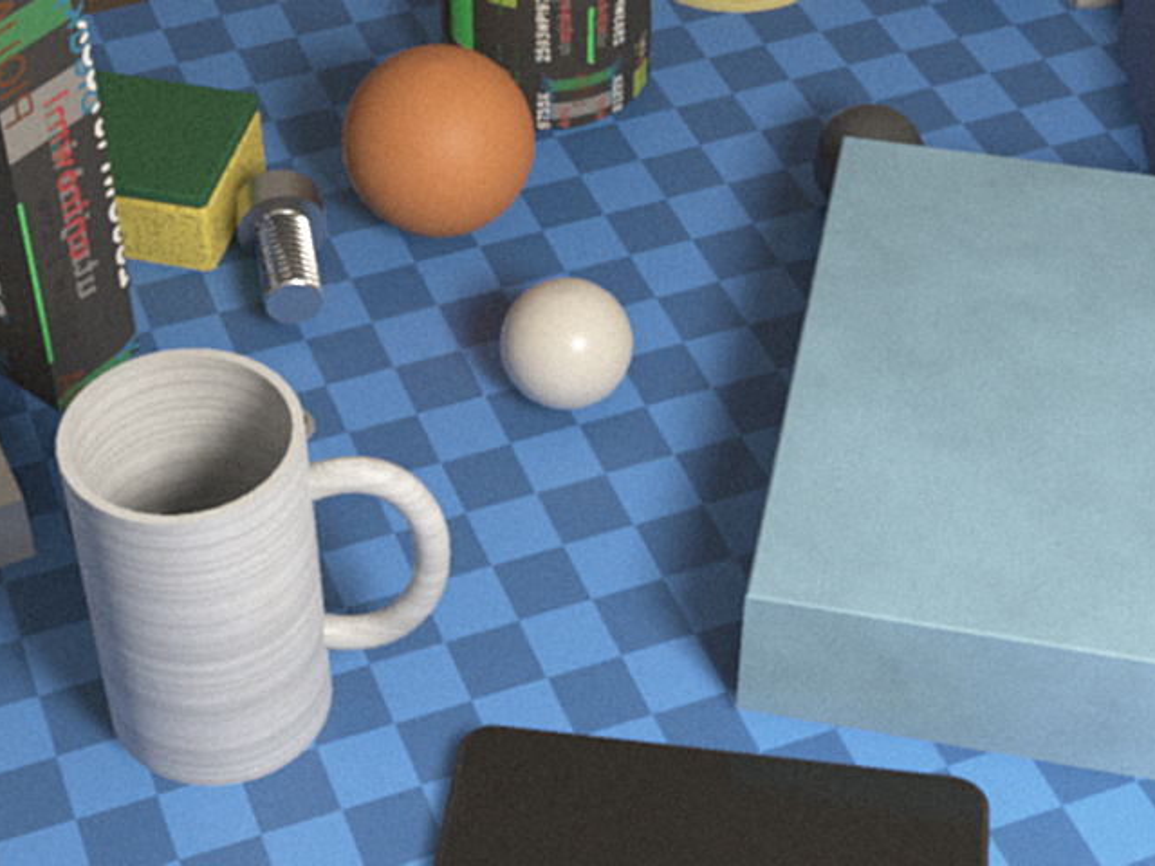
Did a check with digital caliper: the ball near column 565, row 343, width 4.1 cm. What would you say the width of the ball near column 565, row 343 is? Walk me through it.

True span = 4.1 cm, as given
Answer: 4.1 cm
